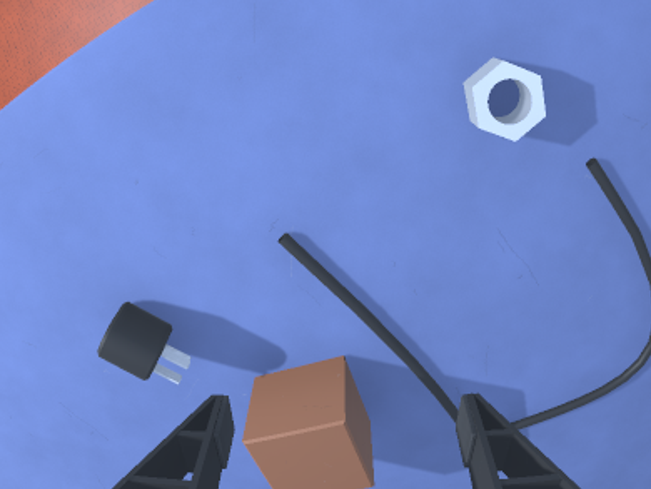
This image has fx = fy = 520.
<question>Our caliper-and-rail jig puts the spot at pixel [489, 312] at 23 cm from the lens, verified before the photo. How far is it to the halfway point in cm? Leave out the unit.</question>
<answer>11.5</answer>
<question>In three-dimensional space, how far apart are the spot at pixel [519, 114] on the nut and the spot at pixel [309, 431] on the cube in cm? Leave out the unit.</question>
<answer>15</answer>
